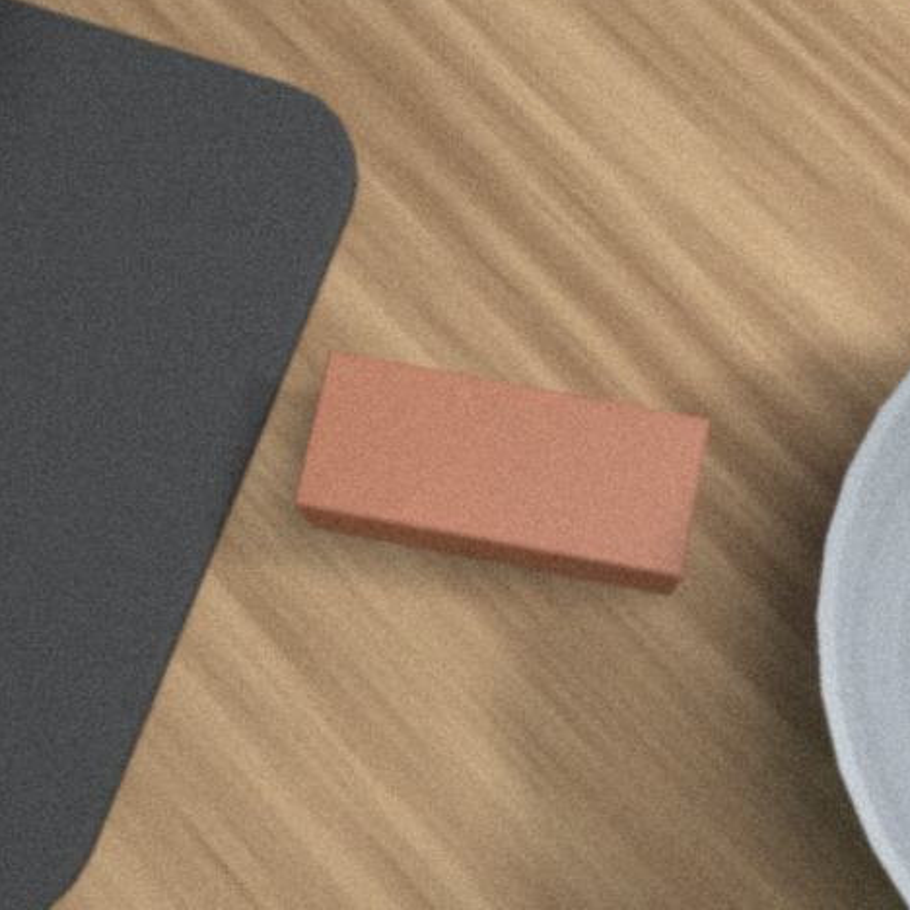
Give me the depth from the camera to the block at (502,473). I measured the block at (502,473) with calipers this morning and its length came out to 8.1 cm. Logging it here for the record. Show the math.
Physical span = 8.1 cm (your figure)
Edges: (309, 438), (693, 508)
Apparent span = sqrt((693 - 309)^2 + (508 - 438)^2) = 390 px
Focal length ≈ 1370 px
Distance from the camera = focal length * physical span / apparent span = 1370 * 8.1 / 390 = 28.5 cm
